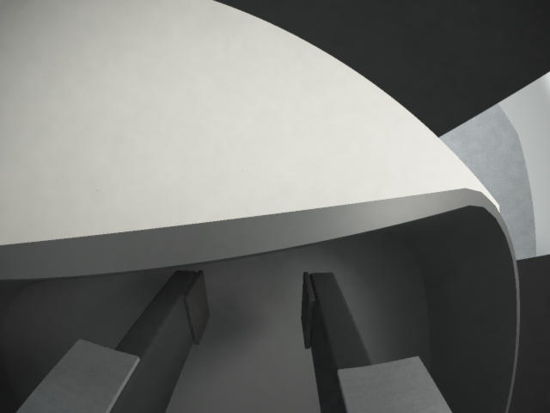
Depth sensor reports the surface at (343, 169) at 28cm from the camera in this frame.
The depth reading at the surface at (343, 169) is 28cm.
